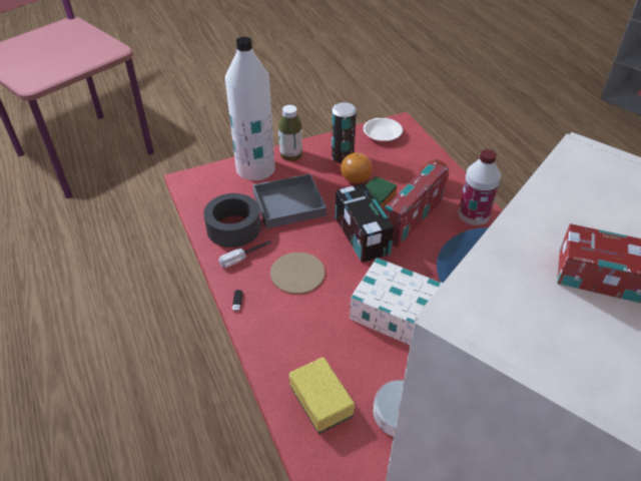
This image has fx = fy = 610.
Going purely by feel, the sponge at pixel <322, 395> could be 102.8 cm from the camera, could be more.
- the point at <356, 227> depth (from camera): 116 cm
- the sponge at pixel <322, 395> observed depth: 93.4 cm
